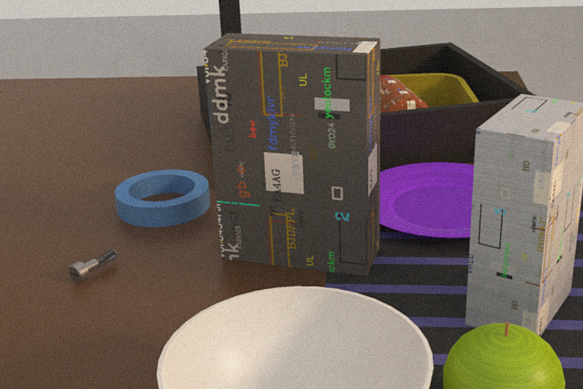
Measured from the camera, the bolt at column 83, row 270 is 80.2 centimeters away.
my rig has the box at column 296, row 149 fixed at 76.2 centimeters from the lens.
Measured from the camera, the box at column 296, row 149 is 76.2 centimeters away.
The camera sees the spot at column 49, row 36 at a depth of 479.9 centimeters.
